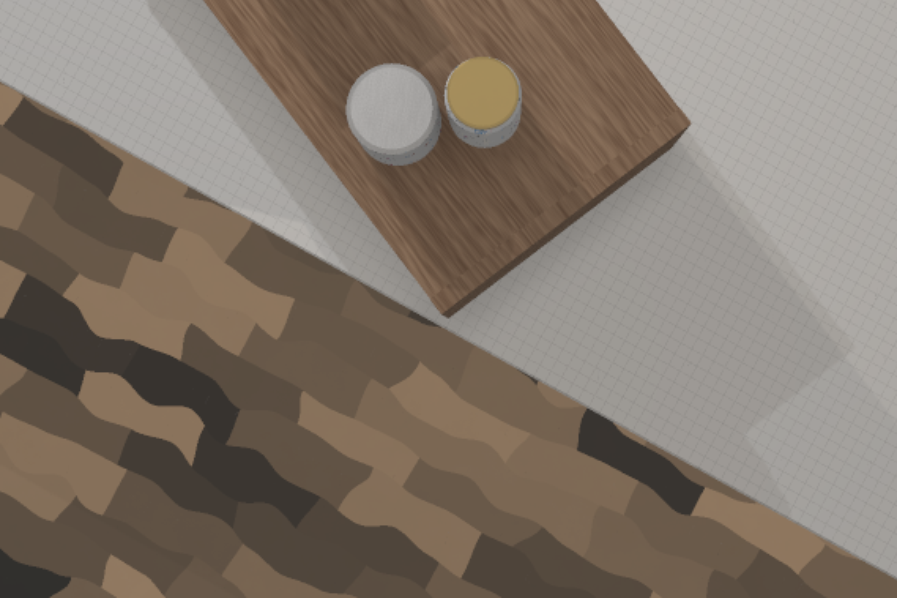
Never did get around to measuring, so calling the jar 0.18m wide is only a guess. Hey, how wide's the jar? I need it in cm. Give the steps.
Distance ≈ 168.6 cm
Edge pixels: (445, 102), (521, 102)
Apparent span = 521 - 445 = 76 px
Focal length ≈ 2130 px
Actual span = distance · apparent span / focal length = 168.6 · 76 / 2130 = 6.0 cm
